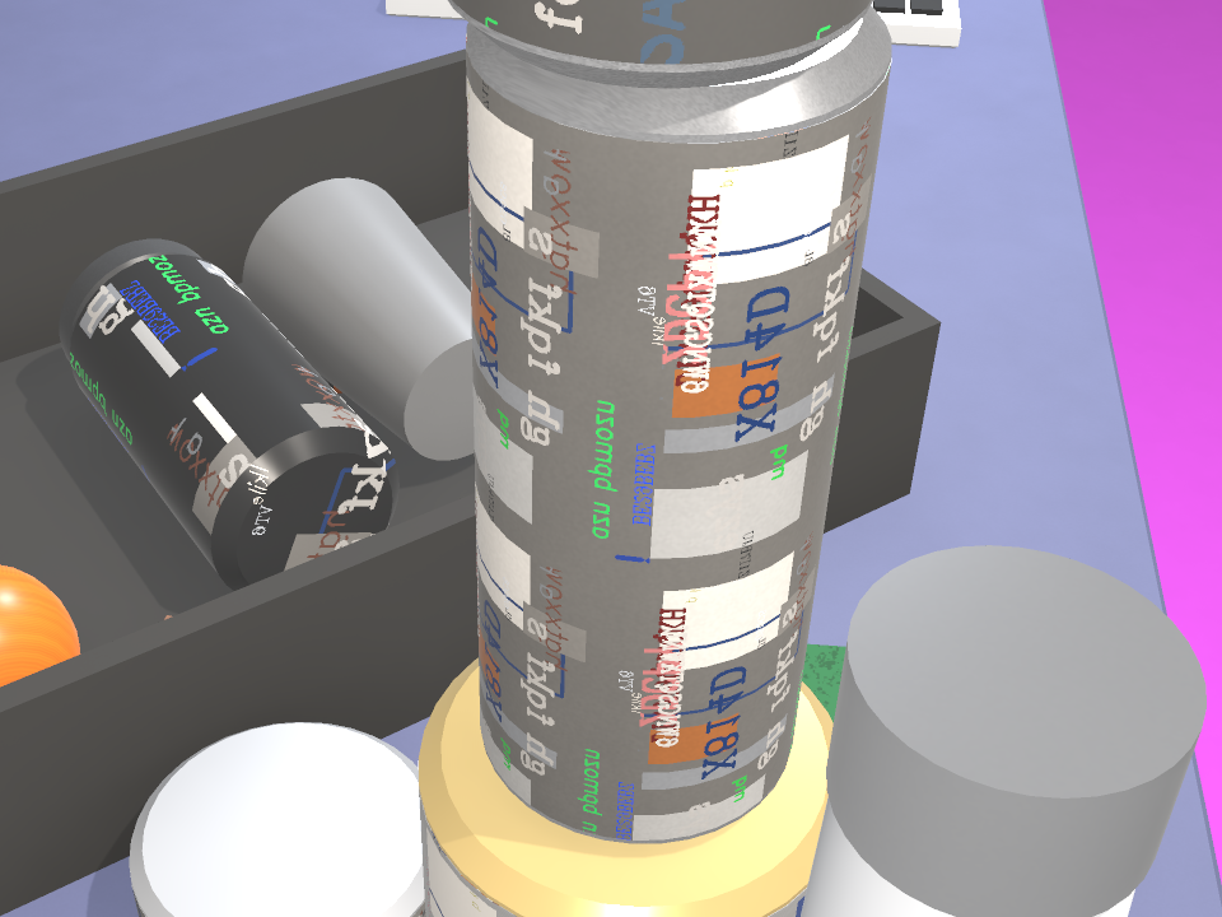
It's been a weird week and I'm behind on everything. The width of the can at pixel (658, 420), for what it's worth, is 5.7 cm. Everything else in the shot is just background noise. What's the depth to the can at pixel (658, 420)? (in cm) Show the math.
Physical size = 5.7 cm (from the question)
Opposite edges: (473, 430), (837, 423)
Size in pixels = sqrt((837 - 473)^2 + (430 - 423)^2) = 364 px
Focal length: about 1760 px
Depth = focal length * physical size / size in pixels = 1760 * 5.7 / 364 = 27.6 cm
